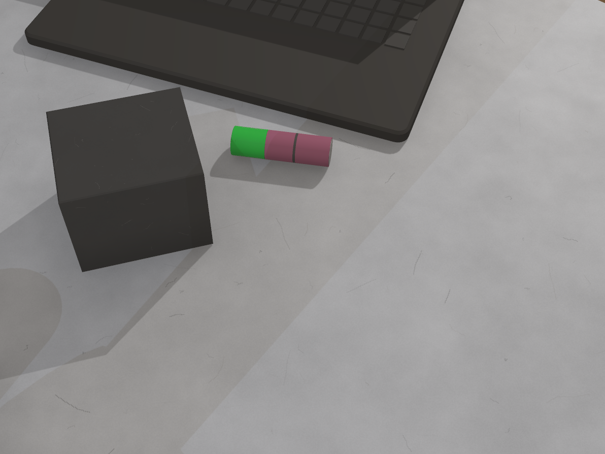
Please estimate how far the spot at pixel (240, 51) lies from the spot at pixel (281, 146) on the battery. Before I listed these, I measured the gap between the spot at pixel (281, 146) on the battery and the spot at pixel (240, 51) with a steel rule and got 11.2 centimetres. 11.2 centimetres.
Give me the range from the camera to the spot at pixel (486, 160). 62 centimetres.
